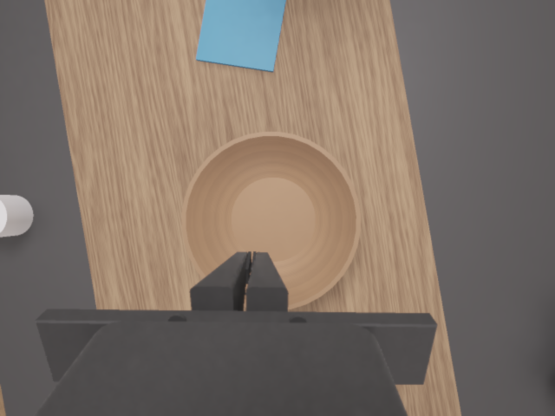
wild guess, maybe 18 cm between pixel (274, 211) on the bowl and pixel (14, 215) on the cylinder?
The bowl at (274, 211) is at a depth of 24 cm.
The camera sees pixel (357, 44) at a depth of 24 cm.
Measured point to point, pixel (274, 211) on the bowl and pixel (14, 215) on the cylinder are 20 cm apart.
